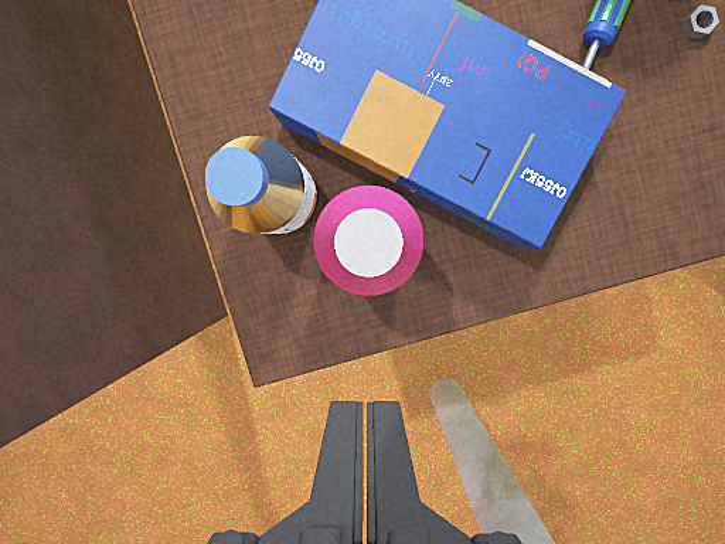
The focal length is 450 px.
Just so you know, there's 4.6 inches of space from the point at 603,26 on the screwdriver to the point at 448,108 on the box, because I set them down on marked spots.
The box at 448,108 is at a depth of 10.1 inches.
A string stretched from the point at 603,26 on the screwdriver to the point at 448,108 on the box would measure 4.6 inches.
